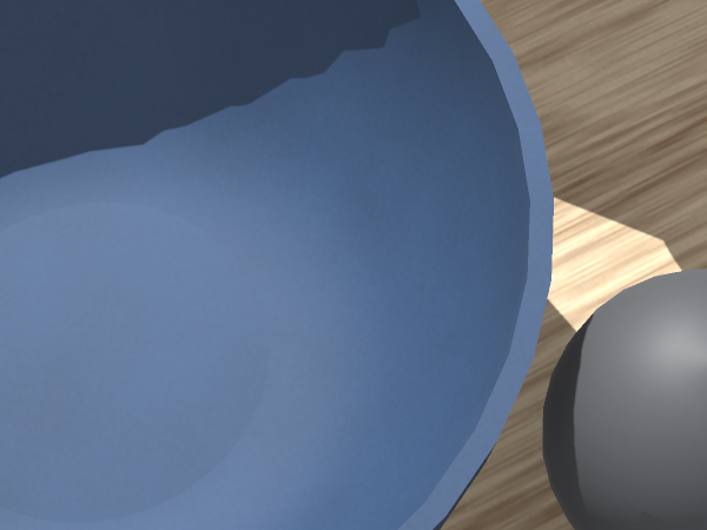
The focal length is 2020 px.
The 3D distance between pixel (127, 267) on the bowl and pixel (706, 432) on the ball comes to 97 millimeters.
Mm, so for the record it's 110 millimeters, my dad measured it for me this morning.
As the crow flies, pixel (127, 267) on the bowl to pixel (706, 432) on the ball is 110 millimeters.
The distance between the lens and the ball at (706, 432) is 273 millimeters.
